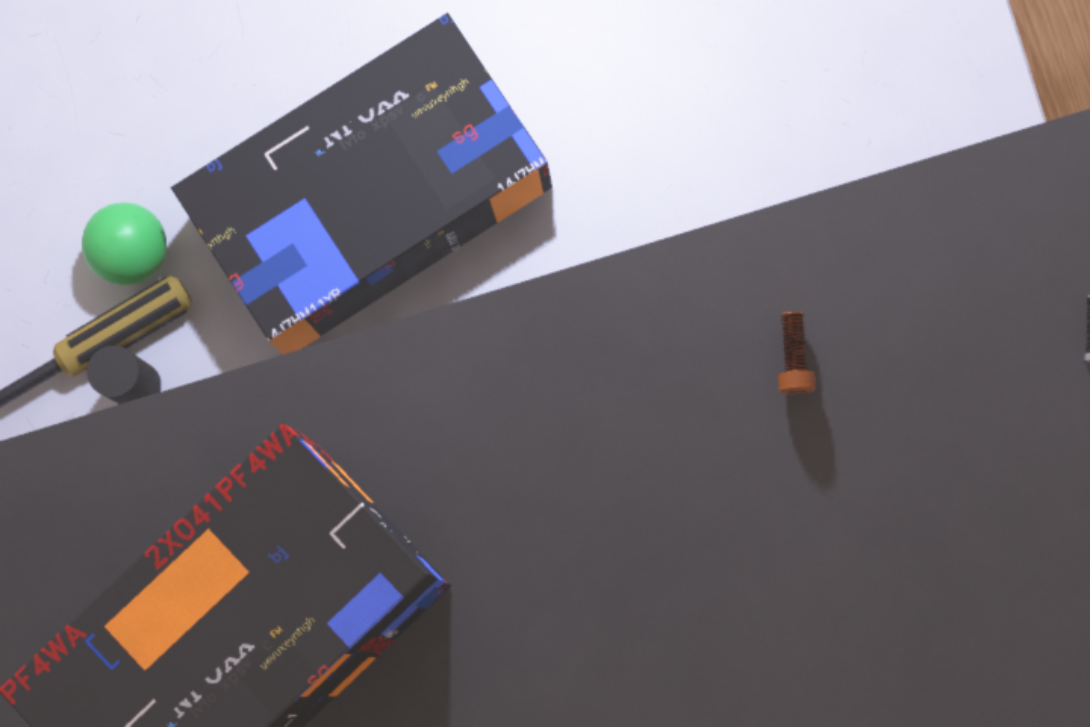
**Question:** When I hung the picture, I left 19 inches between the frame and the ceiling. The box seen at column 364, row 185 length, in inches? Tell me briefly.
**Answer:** Along its longest axis, the box seen at column 364, row 185 measures 6.5 inches.

